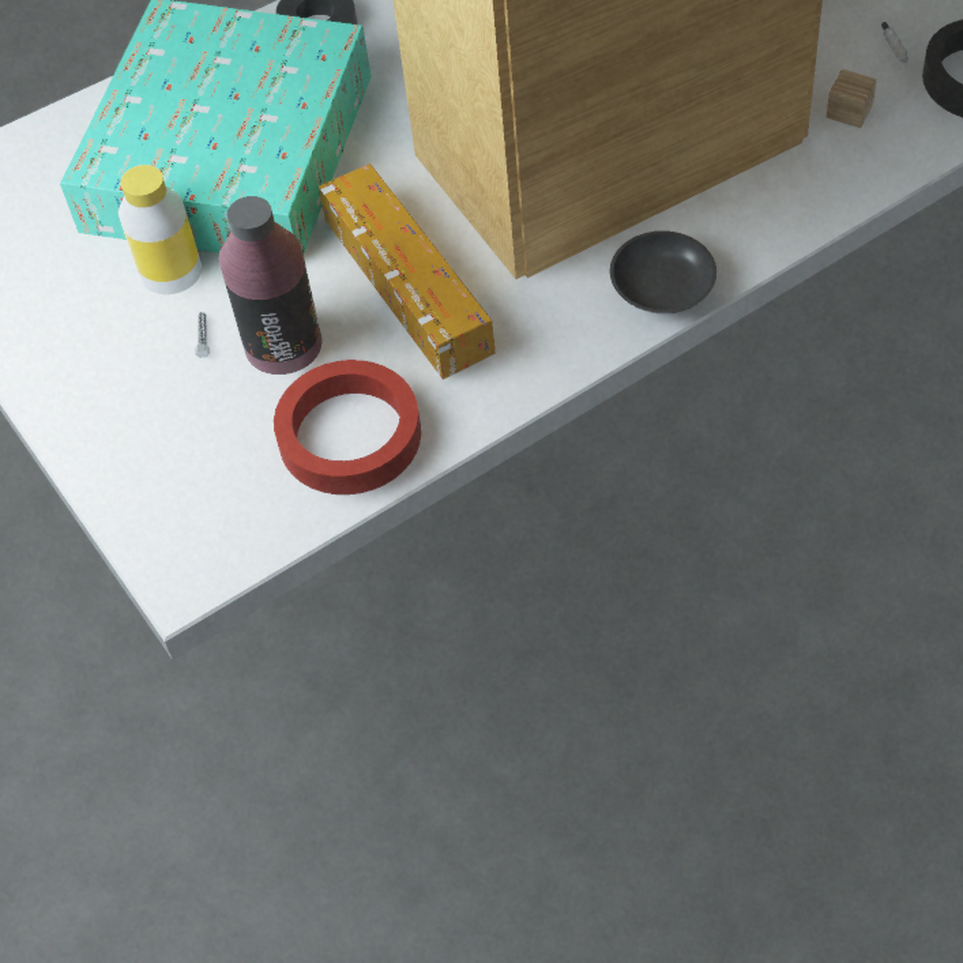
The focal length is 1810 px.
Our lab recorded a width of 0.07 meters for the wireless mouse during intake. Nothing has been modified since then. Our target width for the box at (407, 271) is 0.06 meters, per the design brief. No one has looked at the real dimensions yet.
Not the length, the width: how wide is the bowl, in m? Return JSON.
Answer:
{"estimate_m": 0.08}
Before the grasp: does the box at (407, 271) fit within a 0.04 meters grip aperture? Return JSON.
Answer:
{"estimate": false}
